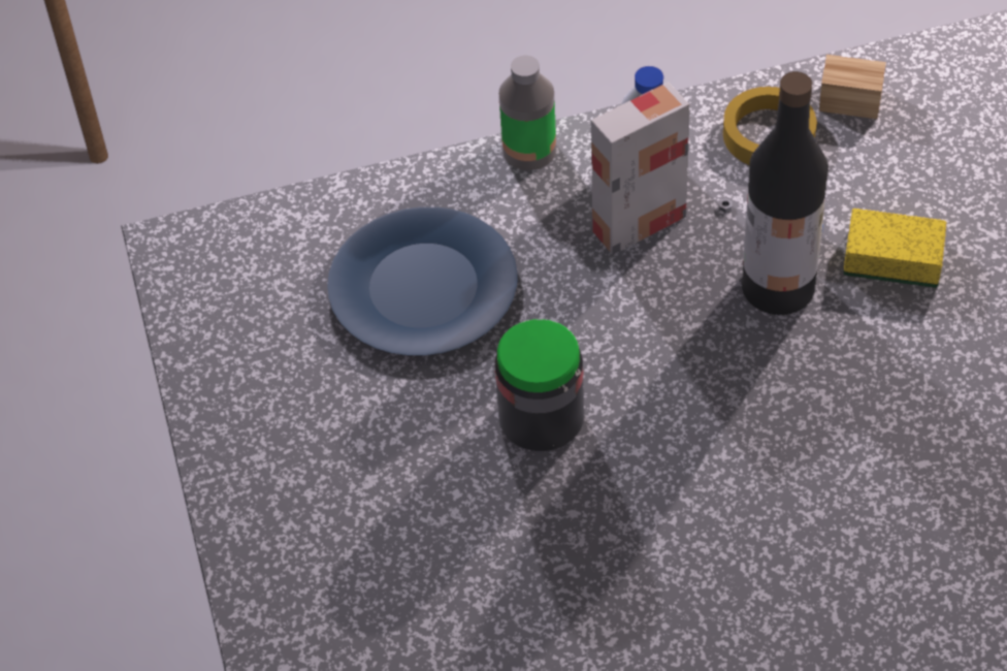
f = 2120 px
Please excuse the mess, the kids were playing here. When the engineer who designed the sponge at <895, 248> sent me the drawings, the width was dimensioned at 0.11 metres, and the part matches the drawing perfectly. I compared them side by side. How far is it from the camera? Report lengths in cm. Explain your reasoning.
True span ≈ 11.0 cm, as given
Opposite edges: (847, 241), (942, 254)
Span in pixels = √((942 − 847)² + (254 − 241)²) = 96 px
Depth = focal length × true span ÷ span in pixels = 2120 × 11.0 ÷ 96 = 242.9 cm
